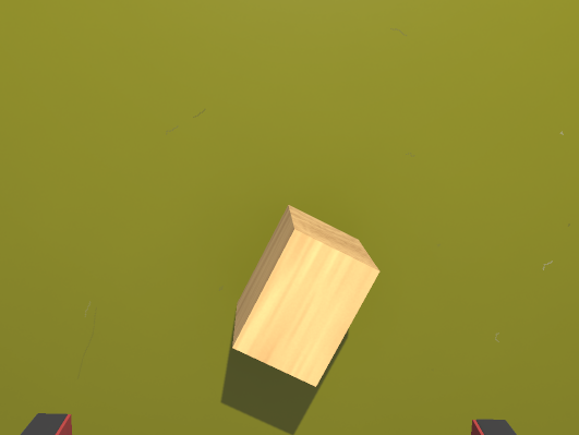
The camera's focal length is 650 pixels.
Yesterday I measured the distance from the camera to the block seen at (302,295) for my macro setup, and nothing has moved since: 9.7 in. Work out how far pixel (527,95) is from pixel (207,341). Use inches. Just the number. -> 7.2
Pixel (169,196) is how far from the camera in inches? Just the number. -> 11.5
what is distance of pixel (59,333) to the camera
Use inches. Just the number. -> 11.8
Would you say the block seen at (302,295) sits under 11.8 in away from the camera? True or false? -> True.
